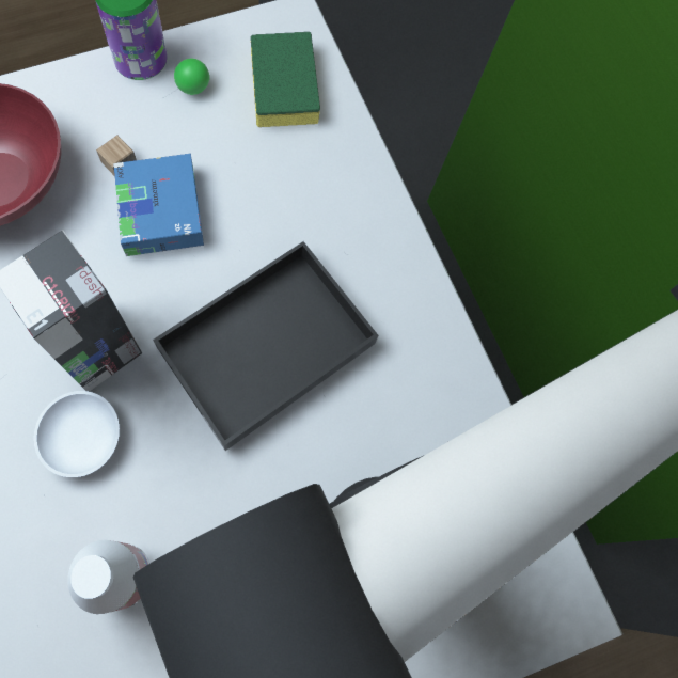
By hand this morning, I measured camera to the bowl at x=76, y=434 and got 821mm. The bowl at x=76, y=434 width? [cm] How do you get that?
Depth ≈ 82.1 cm (as stated)
Edges: (45, 465), (107, 403)
Span in pixels = sqrt((107 - 45)^2 + (465 - 403)^2) = 88 px
Focal length ≈ 740 px
Physical span = depth * span in pixels / focal length = 82.1 * 88 / 740 = 9.8 cm
